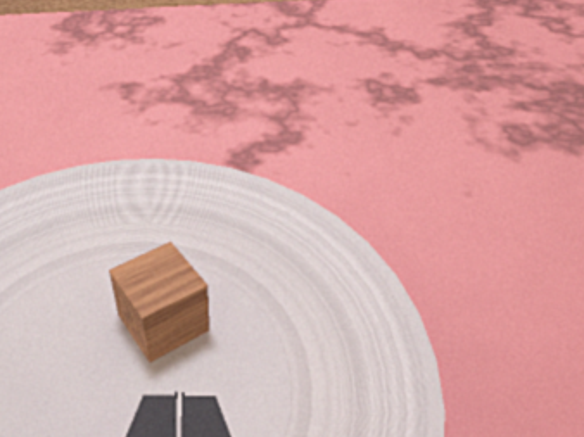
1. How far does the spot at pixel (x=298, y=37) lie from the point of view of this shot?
447 mm.
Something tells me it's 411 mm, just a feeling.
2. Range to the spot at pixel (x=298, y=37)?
447 mm.
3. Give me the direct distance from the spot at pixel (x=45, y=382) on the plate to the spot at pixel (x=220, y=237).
98 mm.
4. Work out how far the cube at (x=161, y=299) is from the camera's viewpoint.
216 mm.
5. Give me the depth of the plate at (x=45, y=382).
217 mm.
